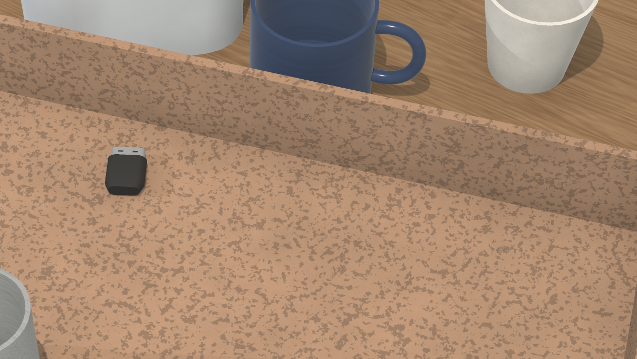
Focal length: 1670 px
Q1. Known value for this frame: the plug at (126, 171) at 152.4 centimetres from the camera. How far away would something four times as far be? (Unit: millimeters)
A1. 6096 millimetres

